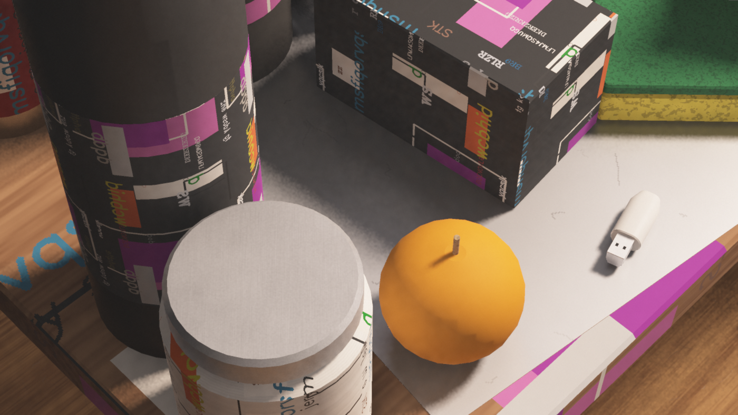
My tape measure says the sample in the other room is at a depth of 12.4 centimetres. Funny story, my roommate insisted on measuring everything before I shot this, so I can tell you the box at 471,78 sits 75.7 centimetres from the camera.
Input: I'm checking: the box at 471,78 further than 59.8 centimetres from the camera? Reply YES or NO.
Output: YES
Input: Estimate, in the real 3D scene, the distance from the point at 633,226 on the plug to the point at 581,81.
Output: about 8.8 centimetres
